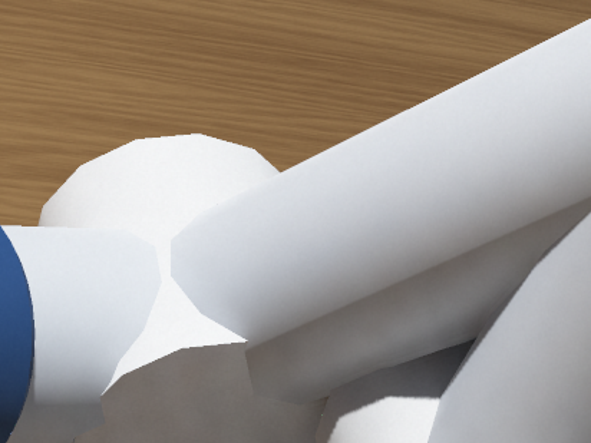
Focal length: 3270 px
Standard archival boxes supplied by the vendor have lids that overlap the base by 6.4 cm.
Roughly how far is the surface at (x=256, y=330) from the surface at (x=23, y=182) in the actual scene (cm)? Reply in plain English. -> Looks like 37.6 cm.
